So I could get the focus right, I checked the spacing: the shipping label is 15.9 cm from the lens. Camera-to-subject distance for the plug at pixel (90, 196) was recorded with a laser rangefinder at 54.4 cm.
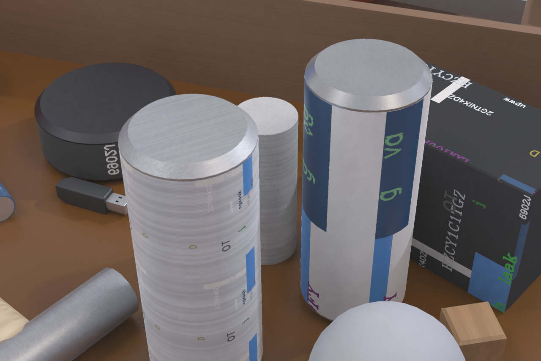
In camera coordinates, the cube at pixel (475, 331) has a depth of 44 cm.
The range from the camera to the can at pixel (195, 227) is 36.3 cm.
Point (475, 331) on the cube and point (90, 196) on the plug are 24.8 cm apart.
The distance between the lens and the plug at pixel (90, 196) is 54.4 cm.
